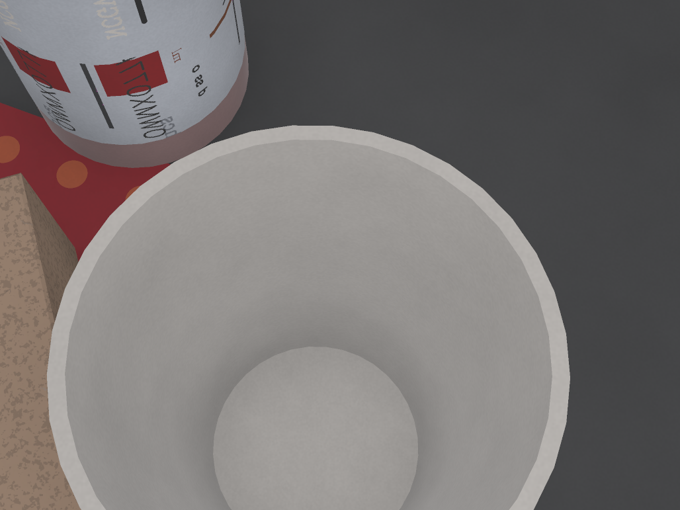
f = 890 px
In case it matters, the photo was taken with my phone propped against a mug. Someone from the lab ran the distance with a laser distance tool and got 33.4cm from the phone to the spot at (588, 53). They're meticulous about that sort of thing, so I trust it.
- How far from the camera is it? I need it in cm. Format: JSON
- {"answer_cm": 33.4}
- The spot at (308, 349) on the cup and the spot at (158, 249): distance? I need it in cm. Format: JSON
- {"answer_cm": 9.9}
